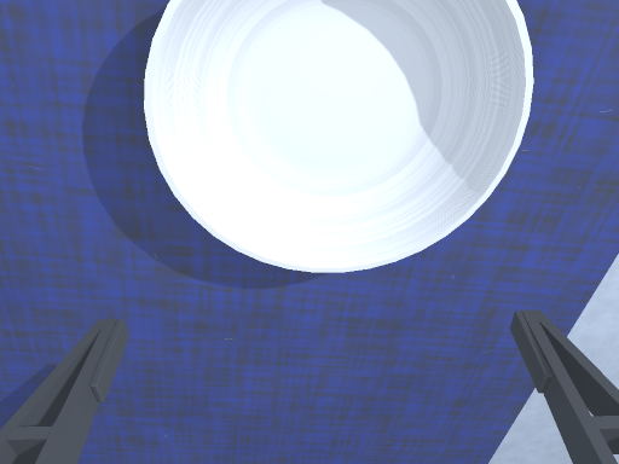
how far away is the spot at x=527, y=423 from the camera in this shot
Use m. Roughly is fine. 1.89 m
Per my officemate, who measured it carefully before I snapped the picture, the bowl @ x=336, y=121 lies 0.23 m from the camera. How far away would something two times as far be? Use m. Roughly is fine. 0.46 m
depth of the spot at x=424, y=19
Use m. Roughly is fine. 0.2 m
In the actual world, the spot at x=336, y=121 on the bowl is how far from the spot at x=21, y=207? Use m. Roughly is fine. 0.16 m
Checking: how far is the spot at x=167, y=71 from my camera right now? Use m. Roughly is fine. 0.19 m
